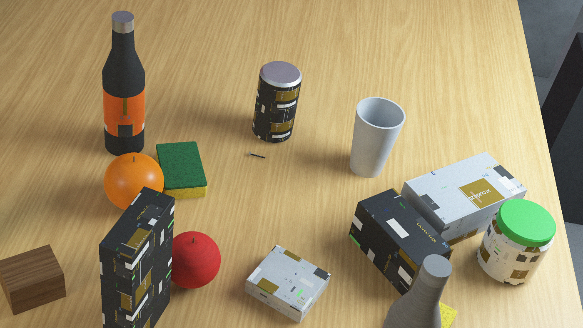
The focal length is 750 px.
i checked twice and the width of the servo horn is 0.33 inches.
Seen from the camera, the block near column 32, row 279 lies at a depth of 35 inches.
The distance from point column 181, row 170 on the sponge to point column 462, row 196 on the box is 16 inches.
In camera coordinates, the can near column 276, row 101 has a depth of 45 inches.
